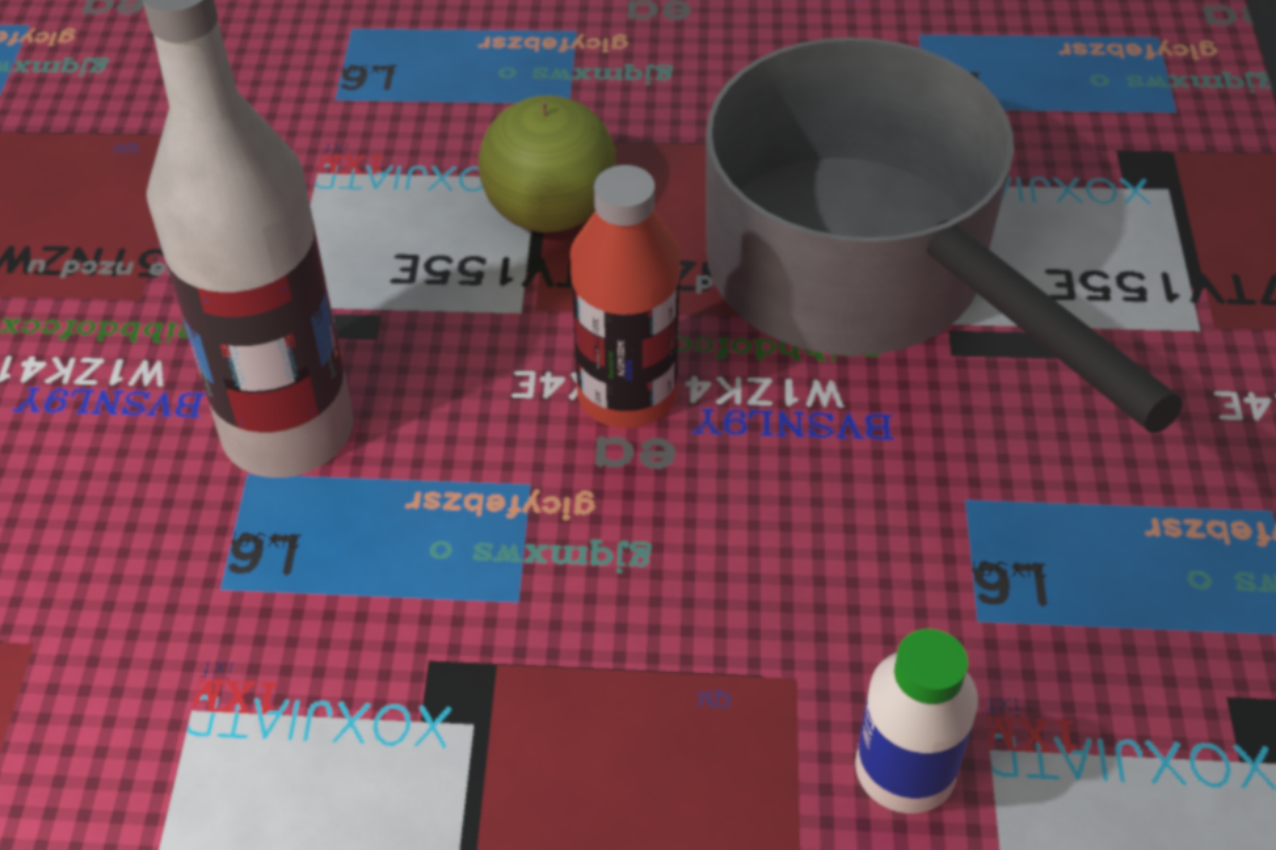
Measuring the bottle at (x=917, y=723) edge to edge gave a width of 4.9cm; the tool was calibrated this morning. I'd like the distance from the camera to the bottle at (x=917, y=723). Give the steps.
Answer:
True size = 4.9 cm (as stated)
Endpoints: (866, 710), (969, 731)
Size in the image = √((969 - 866)² + (731 - 710)²) = 105 px
Focal length ≈ 1720 px
Distance = focal length · true size / size in the image = 1720 · 4.9 / 105 = 80.3 cm
